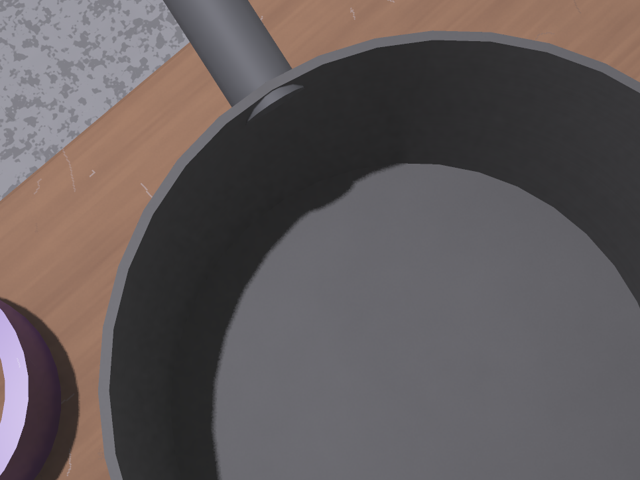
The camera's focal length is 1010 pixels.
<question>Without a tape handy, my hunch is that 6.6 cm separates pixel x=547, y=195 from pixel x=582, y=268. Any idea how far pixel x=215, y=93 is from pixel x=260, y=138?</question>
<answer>10 cm</answer>
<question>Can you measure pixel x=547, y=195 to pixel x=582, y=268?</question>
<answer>The distance is about 3.2 cm.</answer>
